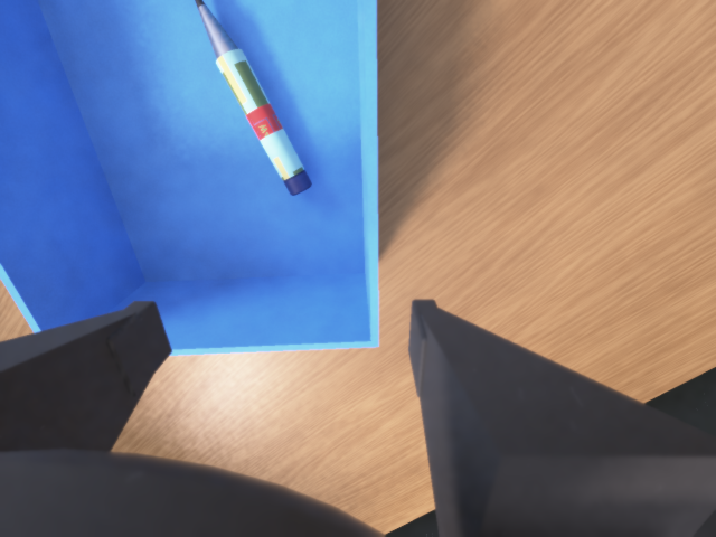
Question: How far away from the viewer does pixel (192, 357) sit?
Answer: 24.8 cm

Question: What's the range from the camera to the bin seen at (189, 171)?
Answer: 18.3 cm

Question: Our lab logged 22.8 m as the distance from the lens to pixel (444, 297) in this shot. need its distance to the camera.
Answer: That 22.8 m doesn't fit this picture. I'd estimate 22.8 cm.

